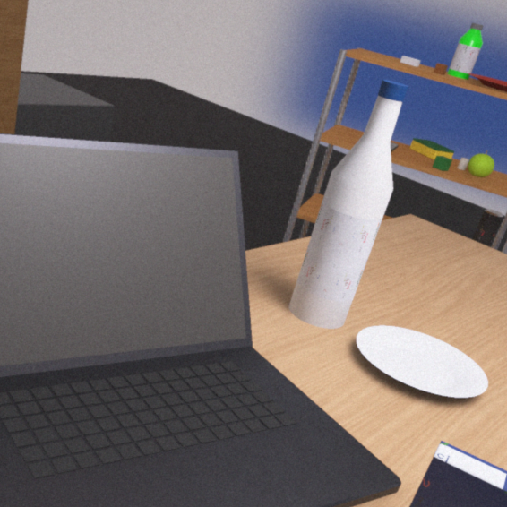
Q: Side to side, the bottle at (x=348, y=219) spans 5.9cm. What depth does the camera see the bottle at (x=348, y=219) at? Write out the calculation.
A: Actual size ≈ 5.9 cm, as given
Edge pixels: (325, 193), (383, 213)
Size in the image = √((383 − 325)² + (213 − 193)²) = 61 px
Focal length ≈ 700 px
Distance = focal length × actual size / size in the image = 700 × 5.9 / 61 = 67.7 cm
